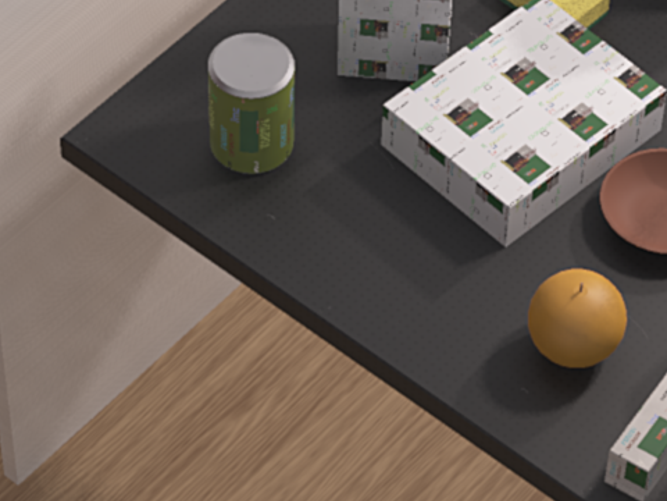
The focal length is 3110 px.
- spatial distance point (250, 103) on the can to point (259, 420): 0.76 m
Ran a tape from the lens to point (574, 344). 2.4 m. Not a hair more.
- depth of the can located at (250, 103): 2.49 m
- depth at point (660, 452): 2.35 m
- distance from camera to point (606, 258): 2.52 m
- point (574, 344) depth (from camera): 2.4 m
